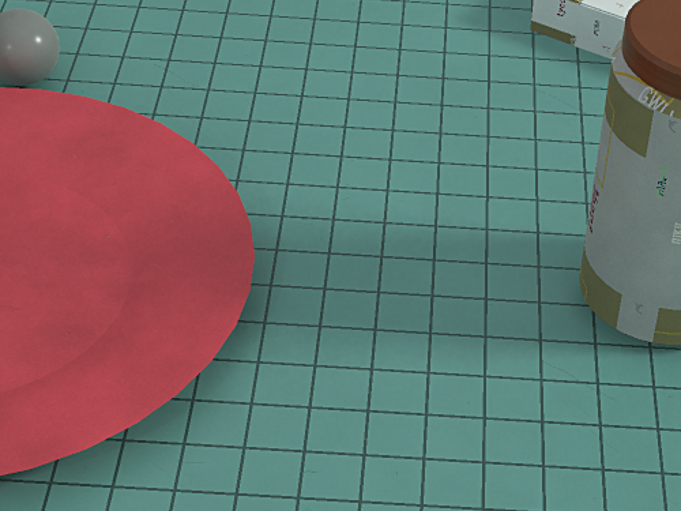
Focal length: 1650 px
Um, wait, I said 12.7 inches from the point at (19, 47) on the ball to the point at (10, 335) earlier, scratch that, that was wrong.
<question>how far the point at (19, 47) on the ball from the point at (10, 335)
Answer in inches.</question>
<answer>7.2 inches.</answer>
